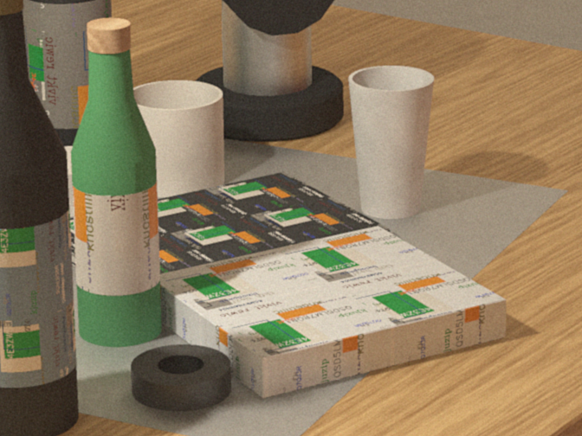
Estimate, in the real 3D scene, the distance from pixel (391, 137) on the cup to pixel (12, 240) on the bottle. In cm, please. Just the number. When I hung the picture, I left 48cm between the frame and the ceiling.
48
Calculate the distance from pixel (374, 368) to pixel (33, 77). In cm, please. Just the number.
52
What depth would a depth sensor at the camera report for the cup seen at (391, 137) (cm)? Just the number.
191
